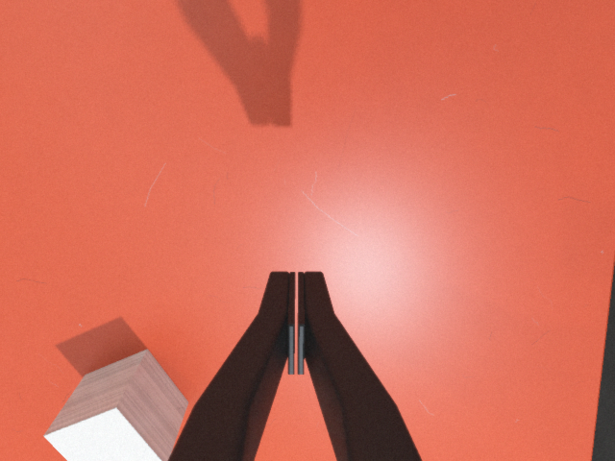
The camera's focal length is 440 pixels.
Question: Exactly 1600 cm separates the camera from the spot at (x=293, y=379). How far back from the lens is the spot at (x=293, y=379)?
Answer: Roughly 26.2 cm. The 1600 cm figure must have the wrong number or unit.

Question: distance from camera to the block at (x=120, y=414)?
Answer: approximately 21.5 cm

